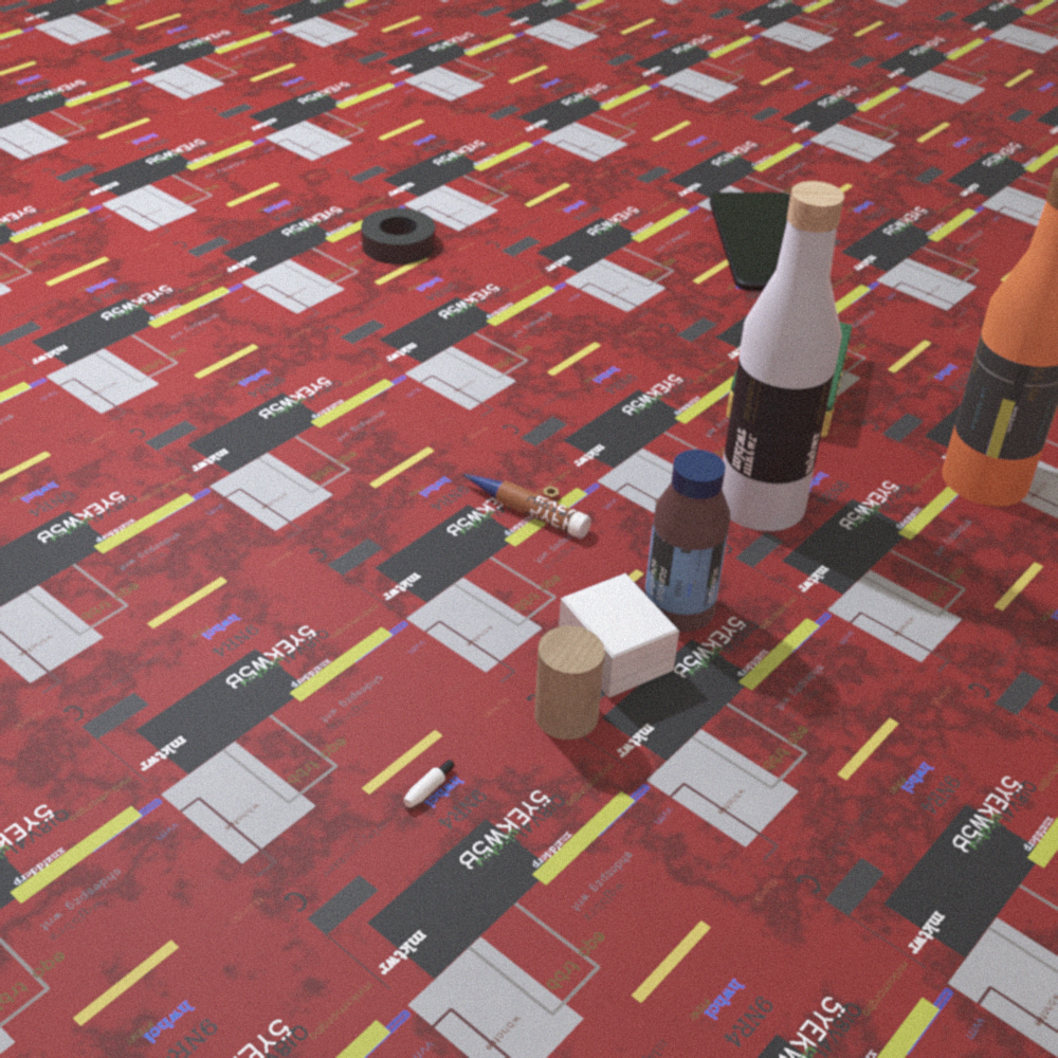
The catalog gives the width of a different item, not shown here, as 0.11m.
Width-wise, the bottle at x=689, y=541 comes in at 0.04m.
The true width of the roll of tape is 0.06m.
